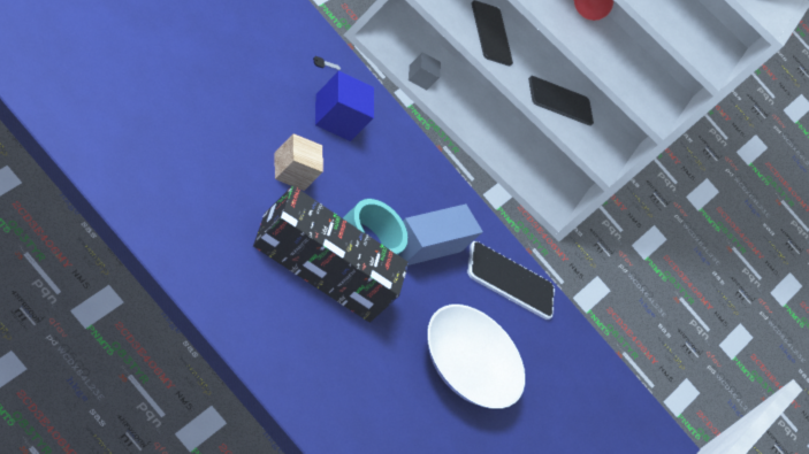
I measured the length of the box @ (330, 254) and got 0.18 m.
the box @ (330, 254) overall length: 0.18 m
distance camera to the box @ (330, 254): 2.98 m
